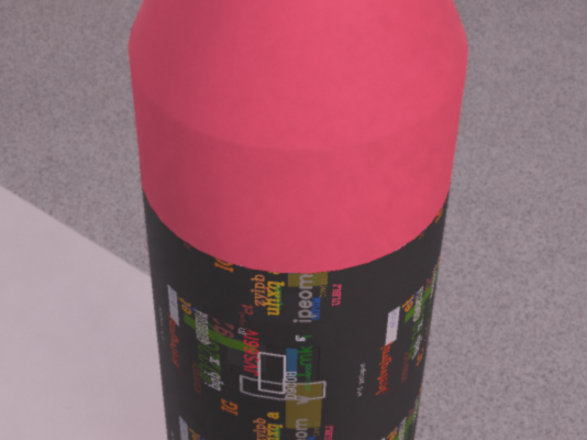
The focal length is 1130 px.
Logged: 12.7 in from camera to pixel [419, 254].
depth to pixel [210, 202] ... 11.6 in.
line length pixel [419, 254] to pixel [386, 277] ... 0.5 in.
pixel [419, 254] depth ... 12.7 in.
